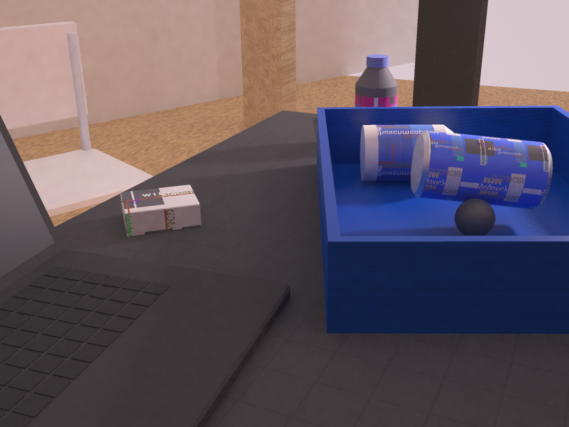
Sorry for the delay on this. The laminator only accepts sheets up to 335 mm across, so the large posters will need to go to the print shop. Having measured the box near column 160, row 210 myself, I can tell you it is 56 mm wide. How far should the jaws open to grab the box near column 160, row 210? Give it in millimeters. 56 mm
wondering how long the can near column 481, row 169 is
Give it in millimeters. 97 mm
